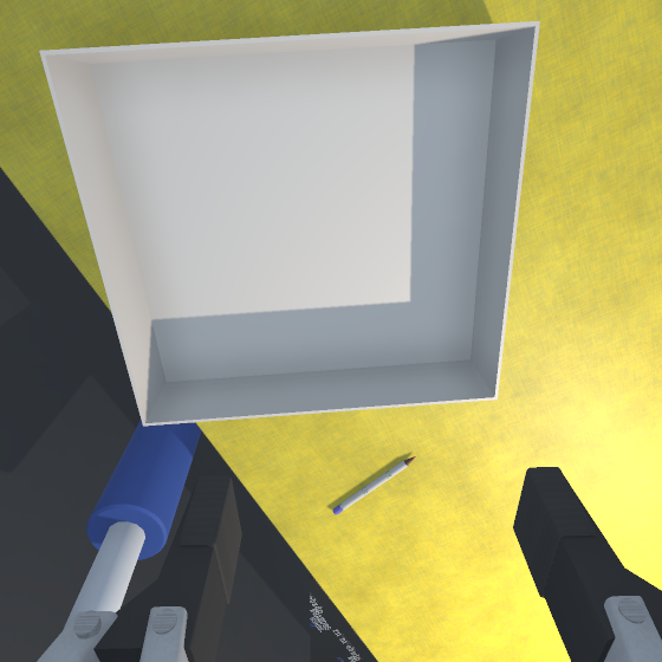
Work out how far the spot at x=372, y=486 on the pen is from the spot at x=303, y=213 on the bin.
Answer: Around 13 inches.
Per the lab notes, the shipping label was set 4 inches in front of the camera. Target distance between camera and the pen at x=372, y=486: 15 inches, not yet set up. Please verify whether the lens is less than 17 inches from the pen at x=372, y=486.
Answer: No.
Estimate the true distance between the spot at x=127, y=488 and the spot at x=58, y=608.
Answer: About 9 inches apart.
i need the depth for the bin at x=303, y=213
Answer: About 16 inches.
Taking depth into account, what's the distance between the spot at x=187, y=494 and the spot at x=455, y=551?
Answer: Around 23 inches, point to point.
